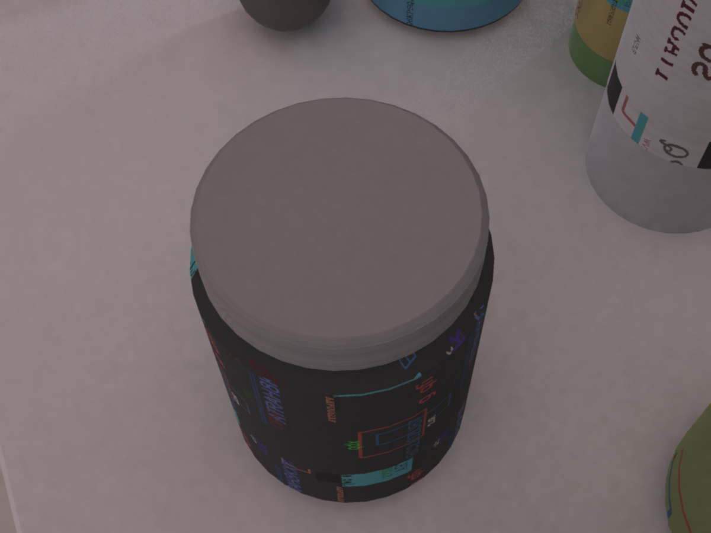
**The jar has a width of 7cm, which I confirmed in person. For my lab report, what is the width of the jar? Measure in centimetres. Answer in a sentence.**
The span of the jar from edge to edge is 7 cm.

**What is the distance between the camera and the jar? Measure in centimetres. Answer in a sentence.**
The z-distance from the camera to the jar is 20.7 cm.

